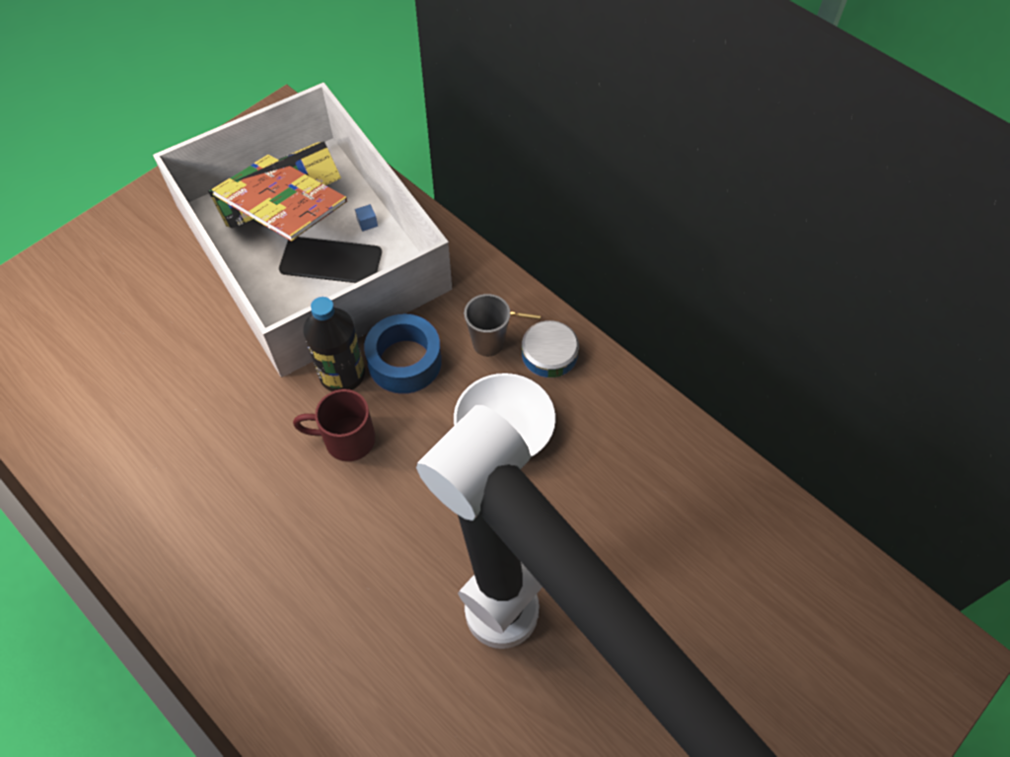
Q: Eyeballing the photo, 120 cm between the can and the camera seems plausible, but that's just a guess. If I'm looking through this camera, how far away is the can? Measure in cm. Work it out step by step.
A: Physical size ≈ 8.3 cm
Opposite edges: (522, 348), (578, 348)
Apparent size = 578 − 522 = 56 px
Focal length ≈ 910 px
Depth = focal length × physical size ÷ apparent size = 910 × 8.3 ÷ 56 = 134.9 cm
